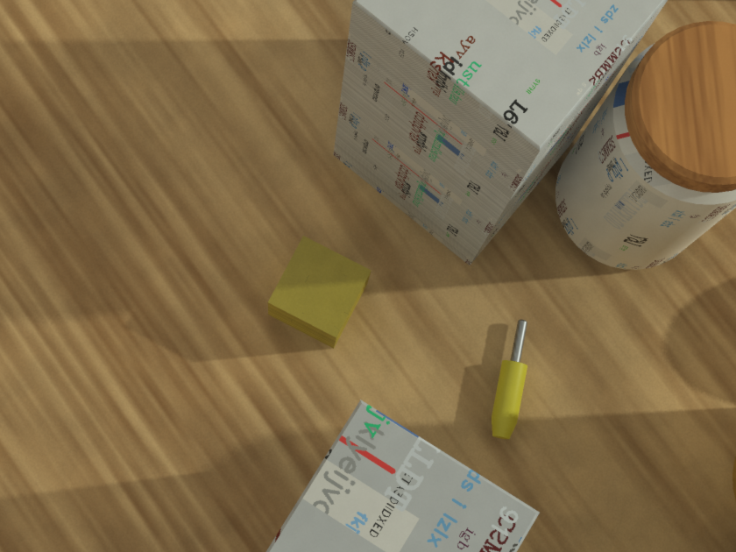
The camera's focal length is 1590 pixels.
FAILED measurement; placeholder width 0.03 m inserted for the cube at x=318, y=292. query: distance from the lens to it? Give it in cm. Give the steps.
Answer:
True size ~ 3.1 cm
Edge pixels: (283, 273), (353, 310)
Size in the image = sqrt((353 - 283)**2 + (310 - 273)**2) = 79 px
Distance from the camera = focal length * true size / size in the image = 1590 * 3.1 / 79 = 62.4 cm
